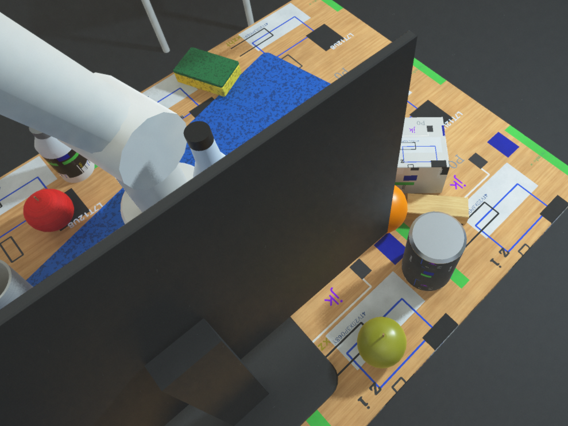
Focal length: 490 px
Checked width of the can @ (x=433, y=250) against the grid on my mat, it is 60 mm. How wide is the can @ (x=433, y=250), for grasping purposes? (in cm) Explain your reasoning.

Real size ~ 6.0 cm, as given
There's nothing to calculate: the width is 6.0 cm.
